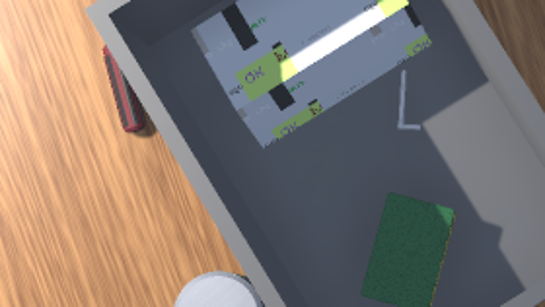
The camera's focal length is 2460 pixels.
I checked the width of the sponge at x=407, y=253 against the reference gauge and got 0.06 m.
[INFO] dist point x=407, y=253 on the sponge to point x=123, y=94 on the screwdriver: 0.29 m
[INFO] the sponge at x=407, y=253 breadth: 0.06 m
